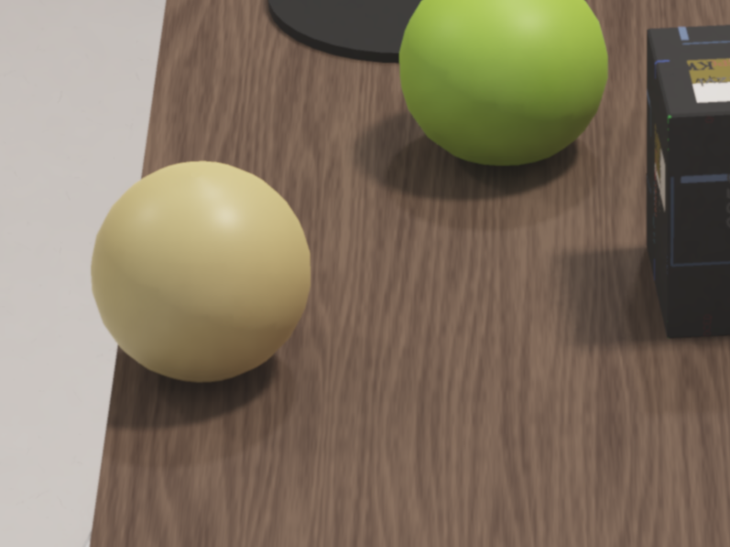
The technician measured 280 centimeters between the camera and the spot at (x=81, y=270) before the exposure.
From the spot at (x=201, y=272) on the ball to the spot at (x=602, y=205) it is 18 centimeters.
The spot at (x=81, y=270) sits 280 centimeters from the camera.
